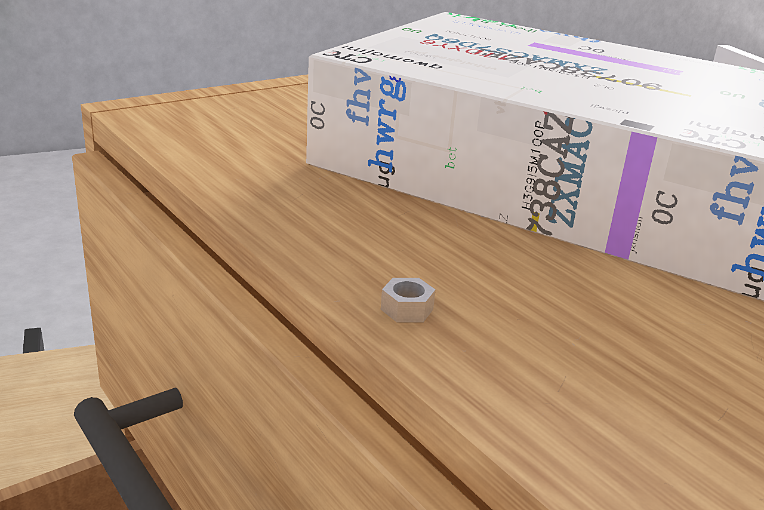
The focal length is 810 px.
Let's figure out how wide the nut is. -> Probably around 0.014 meters.
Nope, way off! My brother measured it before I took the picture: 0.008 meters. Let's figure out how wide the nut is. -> 0.008 meters, as you mentioned.
